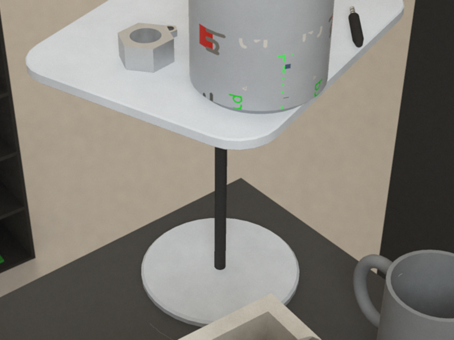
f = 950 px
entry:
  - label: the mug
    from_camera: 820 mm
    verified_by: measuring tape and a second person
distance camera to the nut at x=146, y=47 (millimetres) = 714
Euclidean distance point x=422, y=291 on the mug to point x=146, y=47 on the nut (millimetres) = 325
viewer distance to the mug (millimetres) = 820
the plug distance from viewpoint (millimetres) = 756
